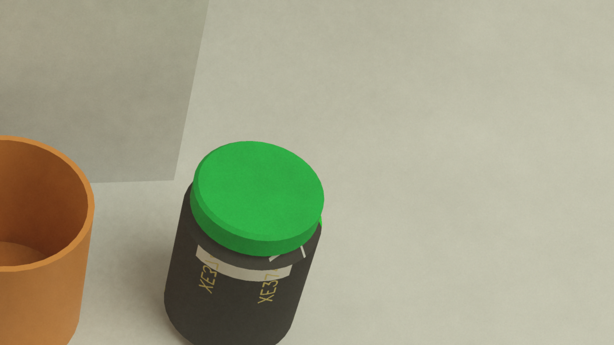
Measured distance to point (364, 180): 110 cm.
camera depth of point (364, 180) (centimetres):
110
